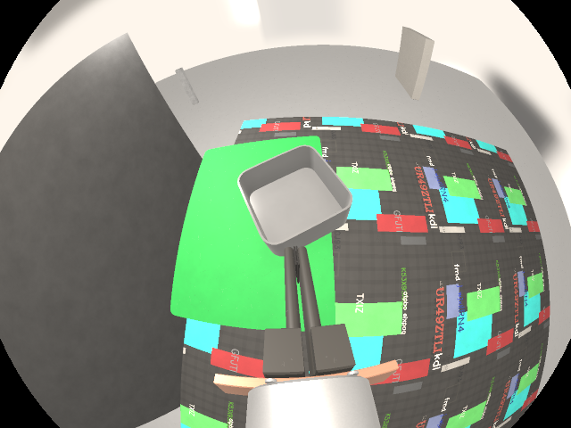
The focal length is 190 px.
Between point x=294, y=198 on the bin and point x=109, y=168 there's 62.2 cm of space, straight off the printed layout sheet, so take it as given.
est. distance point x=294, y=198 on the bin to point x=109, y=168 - 62.2 cm.
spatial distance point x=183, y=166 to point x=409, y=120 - 239.8 cm.
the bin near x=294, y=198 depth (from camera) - 52.3 cm.
